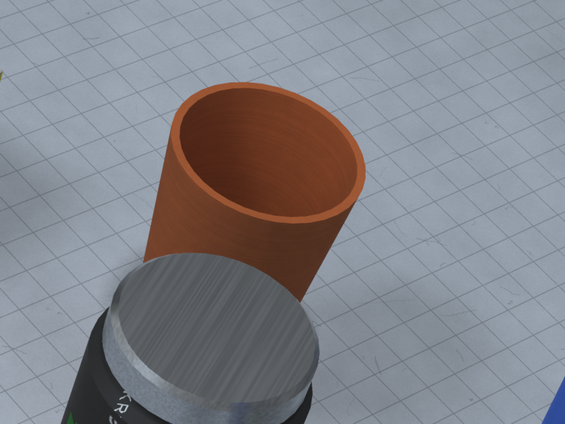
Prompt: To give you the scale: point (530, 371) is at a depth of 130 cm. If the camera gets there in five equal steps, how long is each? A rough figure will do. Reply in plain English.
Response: Going by the figure you gave, it's 26 cm.

